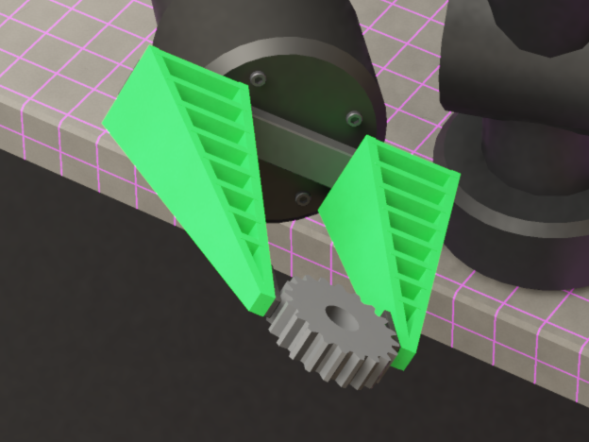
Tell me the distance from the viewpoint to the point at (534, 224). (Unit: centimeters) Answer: 141.3 centimetres
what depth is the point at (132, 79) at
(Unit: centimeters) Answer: 112.3 centimetres
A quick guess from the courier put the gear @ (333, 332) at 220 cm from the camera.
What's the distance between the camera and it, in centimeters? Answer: 105.5 centimetres
